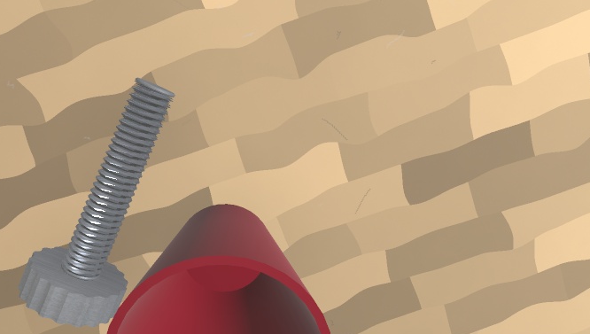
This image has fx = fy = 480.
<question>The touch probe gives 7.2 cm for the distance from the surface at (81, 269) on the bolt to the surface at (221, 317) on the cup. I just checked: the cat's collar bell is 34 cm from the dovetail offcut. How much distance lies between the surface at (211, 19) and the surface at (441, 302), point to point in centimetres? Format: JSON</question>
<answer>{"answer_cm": 20.3}</answer>
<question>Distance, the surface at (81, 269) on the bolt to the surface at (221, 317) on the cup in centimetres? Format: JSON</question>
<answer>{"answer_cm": 7.2}</answer>
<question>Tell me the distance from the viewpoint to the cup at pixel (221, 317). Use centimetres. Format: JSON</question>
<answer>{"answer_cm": 23.8}</answer>
